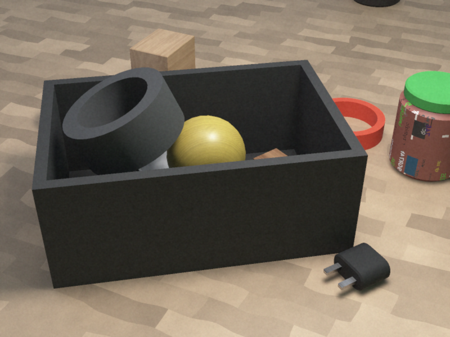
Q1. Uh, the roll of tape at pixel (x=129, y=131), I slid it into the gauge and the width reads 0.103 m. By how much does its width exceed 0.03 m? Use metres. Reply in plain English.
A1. That comes to 0.073 m.

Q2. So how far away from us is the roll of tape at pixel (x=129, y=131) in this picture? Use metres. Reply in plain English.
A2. 0.572 m from the camera.

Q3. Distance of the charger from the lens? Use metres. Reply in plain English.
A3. It's 0.603 m away.

